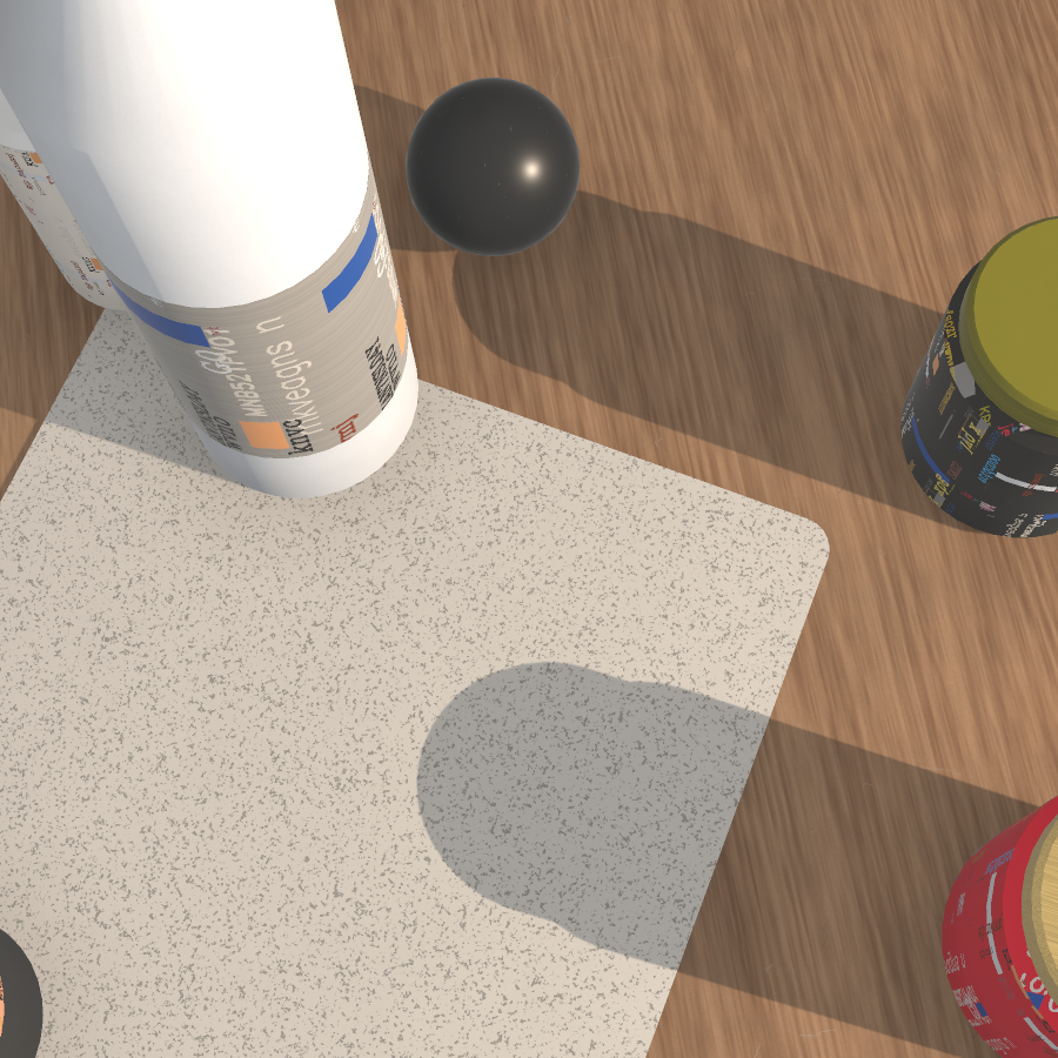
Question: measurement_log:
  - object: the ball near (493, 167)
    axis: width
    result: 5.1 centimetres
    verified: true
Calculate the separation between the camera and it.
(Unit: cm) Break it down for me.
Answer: Real size = 5.1 cm (as stated)
Opposite edges: (406, 166), (578, 166)
Size in the image = 578 − 406 = 172 px
Focal length ≈ 1620 px
Depth = focal length × real size ÷ size in the image = 1620 × 5.1 ÷ 172 = 48.0 cm
